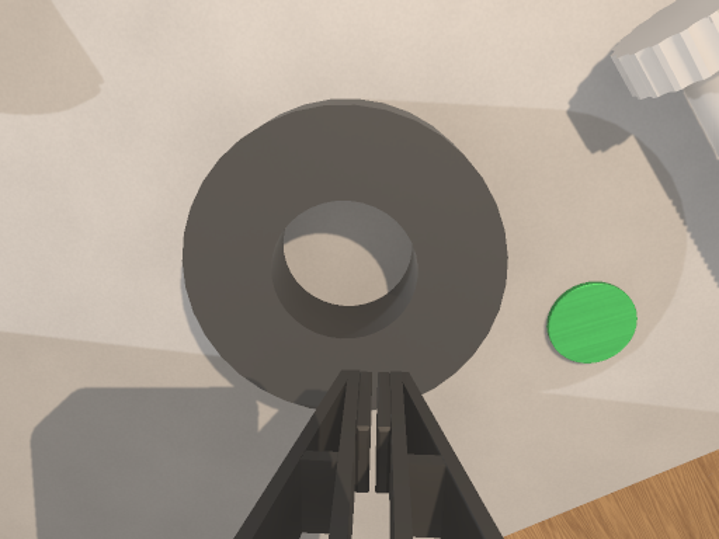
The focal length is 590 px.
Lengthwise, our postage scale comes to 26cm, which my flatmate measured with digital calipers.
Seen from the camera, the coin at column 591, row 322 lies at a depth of 15cm.
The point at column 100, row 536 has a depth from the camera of 18cm.
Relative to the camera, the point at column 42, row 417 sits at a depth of 17cm.
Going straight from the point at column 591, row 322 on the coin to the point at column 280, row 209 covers 8cm.
